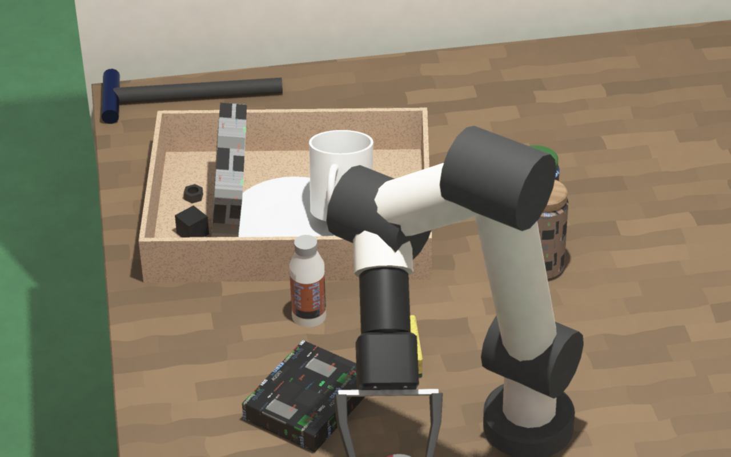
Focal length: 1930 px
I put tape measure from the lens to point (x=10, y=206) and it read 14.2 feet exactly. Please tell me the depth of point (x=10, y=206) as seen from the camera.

The range from the camera to point (x=10, y=206) is 14.2 feet.

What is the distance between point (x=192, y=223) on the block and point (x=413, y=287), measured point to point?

In the real scene, point (x=192, y=223) on the block and point (x=413, y=287) are separated by 1.2 feet, point to point.

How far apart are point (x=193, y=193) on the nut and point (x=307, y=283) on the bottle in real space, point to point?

The direct distance between point (x=193, y=193) on the nut and point (x=307, y=283) on the bottle works out to 1.2 feet.

